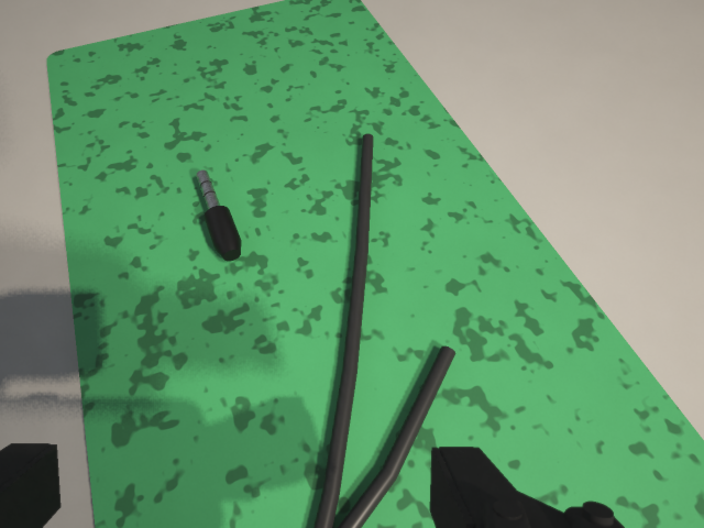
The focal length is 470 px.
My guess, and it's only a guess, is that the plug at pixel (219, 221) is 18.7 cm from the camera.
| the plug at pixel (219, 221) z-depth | 21.8 cm |
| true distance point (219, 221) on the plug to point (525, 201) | 15.7 cm |
